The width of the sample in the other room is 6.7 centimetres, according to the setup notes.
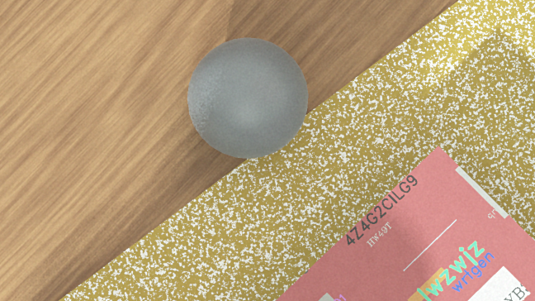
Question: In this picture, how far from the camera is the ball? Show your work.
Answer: Physical span ~ 5.5 cm
Edges: (205, 56), (290, 141)
Apparent span = sqrt((290 - 205)**2 + (141 - 56)**2) = 120 px
Focal length ~ 1910 px
Distance from the camera = focal length * physical span / apparent span = 1910 * 5.5 / 120 = 87.5 cm
